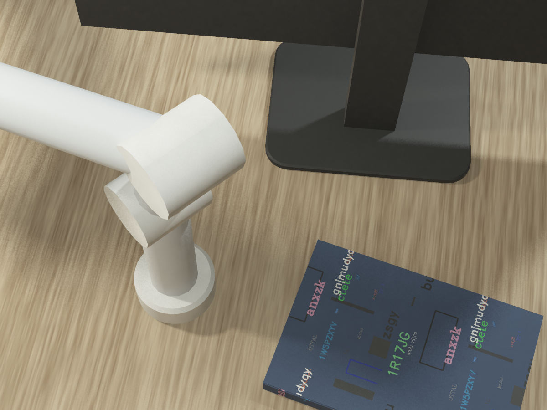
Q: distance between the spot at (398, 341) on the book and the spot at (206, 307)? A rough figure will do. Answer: 0.19 metres
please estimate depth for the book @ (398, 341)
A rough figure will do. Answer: 0.88 metres
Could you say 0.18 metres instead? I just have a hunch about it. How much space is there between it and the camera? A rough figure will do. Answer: 0.88 metres
